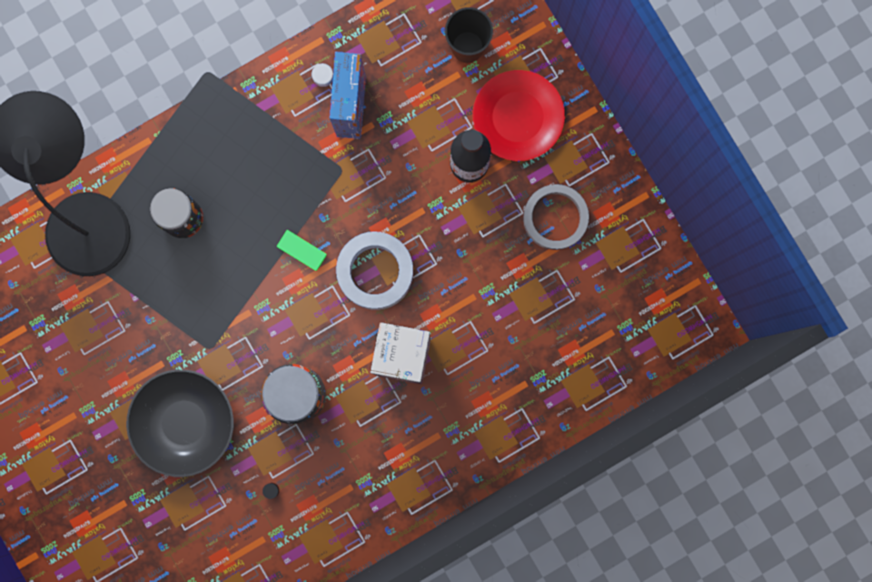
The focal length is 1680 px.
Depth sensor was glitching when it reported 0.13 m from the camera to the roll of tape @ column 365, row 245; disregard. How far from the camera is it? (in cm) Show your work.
Physical size: about 11.4 cm
Endpoints: (341, 287), (408, 254)
Apparent size = sqrt((408 - 341)^2 + (287 - 254)^2) = 75 px
Depth = focal length * physical size / apparent size = 1680 * 11.4 / 75 = 255.4 cm
